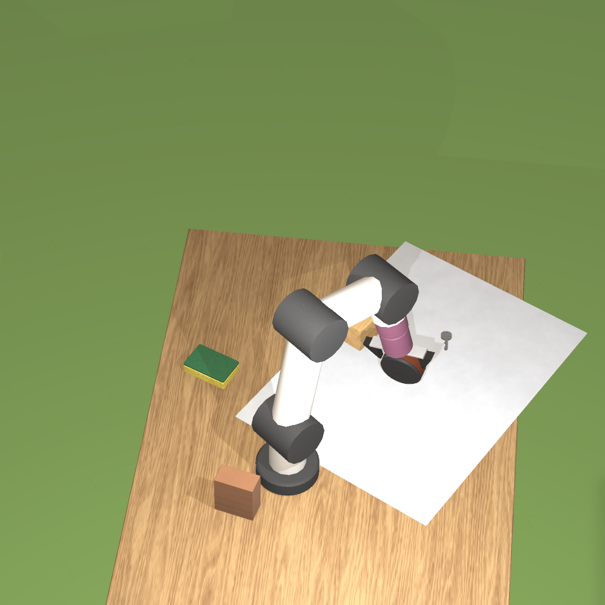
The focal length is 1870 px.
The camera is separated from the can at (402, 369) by 3.61 meters.
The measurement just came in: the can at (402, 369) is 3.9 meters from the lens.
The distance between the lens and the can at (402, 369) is 3.9 meters.
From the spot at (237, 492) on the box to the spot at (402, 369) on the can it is 0.46 meters.
